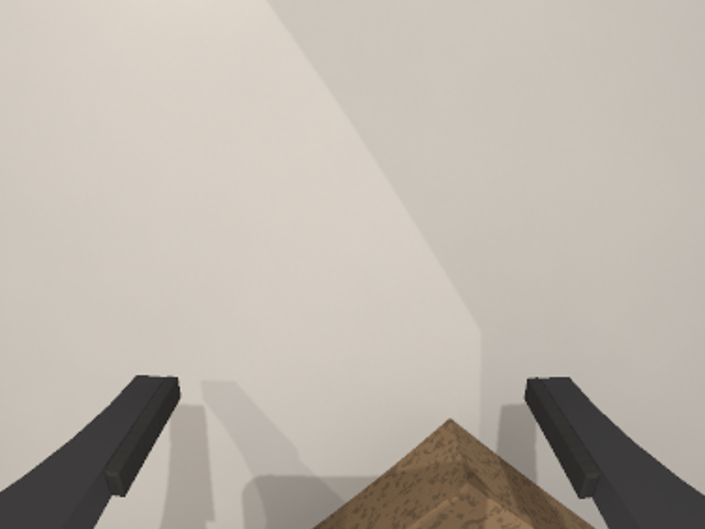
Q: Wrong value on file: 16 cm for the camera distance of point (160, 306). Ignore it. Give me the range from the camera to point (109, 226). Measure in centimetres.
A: About 9.8 centimetres.
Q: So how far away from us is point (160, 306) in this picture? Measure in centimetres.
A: The camera is 10.3 centimetres from point (160, 306).
